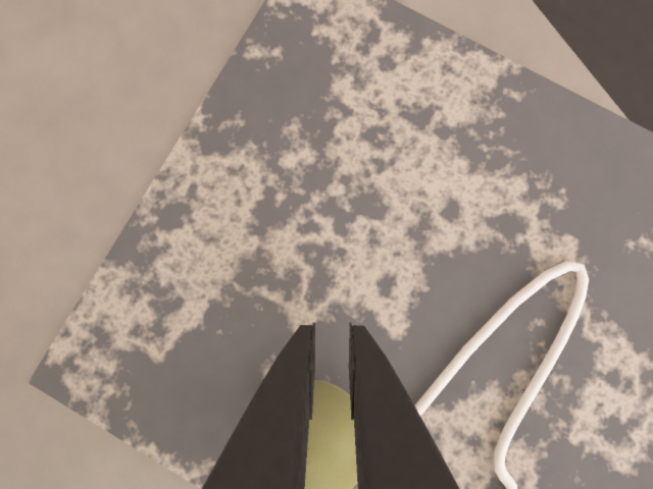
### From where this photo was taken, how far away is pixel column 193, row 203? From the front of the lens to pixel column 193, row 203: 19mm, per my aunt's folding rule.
Roughly 313mm. The 19mm figure must have the wrong number or unit.

